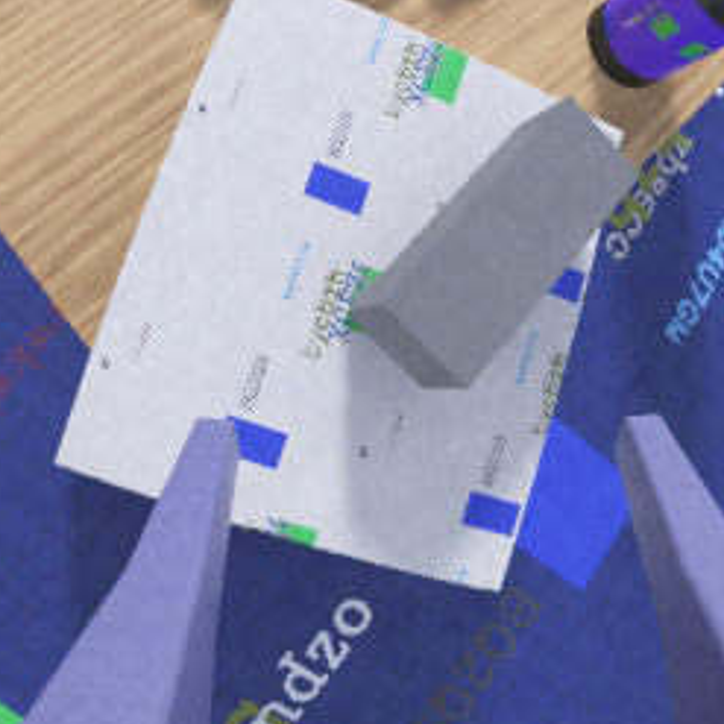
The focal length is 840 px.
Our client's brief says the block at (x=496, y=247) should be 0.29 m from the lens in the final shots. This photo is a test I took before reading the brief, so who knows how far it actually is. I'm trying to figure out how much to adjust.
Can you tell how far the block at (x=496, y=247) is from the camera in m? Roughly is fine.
0.2
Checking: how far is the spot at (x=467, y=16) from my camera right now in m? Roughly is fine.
0.33
